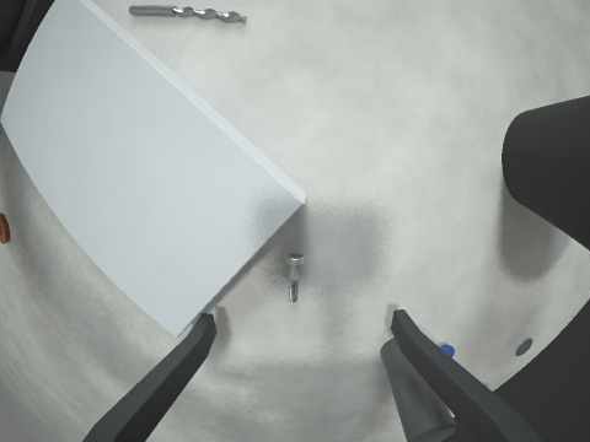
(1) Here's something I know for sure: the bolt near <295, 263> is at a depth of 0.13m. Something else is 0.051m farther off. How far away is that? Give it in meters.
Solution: 0.181m.
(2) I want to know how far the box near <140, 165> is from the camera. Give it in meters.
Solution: Roughly 0.103m.
